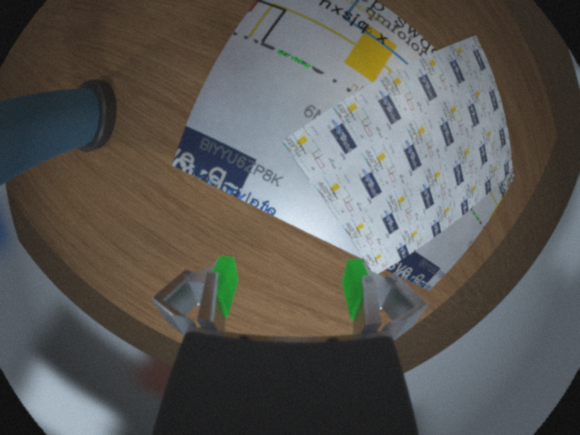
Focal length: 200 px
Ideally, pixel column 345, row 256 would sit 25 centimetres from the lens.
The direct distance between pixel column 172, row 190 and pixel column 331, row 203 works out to 17.3 centimetres.
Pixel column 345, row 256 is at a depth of 24 centimetres.
